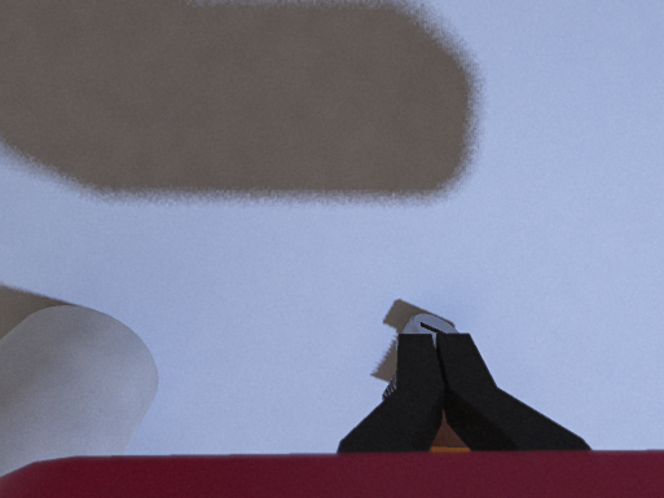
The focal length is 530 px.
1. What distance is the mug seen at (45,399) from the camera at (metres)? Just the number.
0.214
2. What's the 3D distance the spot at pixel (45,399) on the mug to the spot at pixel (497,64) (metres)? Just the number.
0.22
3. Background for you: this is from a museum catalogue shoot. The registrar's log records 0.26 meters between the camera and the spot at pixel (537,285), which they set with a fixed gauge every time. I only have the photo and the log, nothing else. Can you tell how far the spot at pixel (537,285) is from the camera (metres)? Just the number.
0.26
